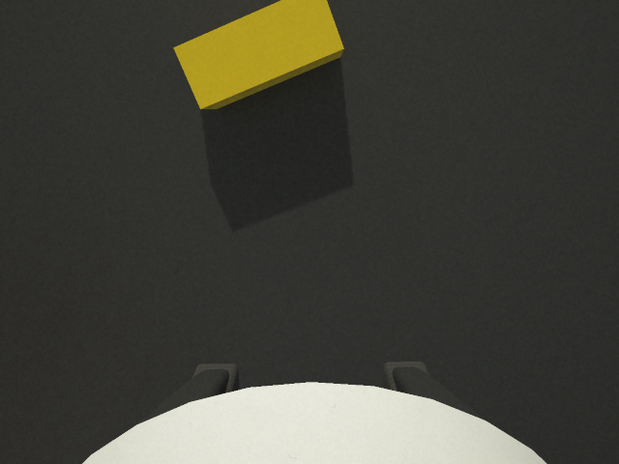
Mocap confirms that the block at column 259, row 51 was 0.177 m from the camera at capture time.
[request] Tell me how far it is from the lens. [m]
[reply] 0.177 metres
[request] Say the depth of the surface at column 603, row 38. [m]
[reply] 0.2 metres
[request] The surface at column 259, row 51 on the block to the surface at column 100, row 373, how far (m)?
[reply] 0.179 metres
